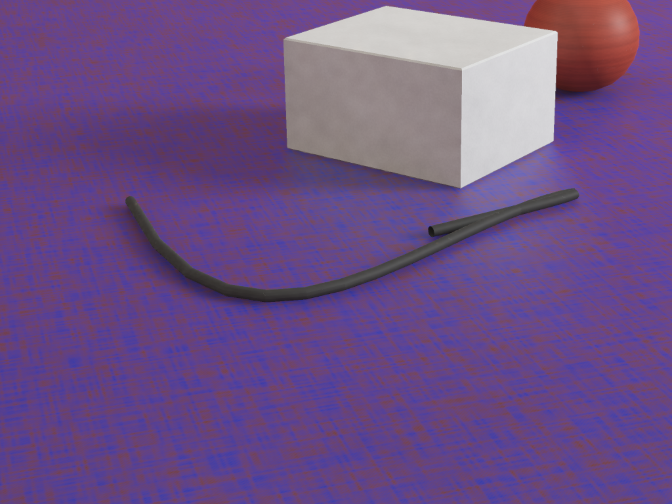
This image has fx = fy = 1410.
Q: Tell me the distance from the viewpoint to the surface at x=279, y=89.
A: About 772 mm
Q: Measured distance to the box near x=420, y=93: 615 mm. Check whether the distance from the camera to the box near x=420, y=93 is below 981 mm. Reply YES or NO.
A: YES
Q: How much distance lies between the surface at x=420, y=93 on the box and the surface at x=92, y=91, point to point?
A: About 236 mm
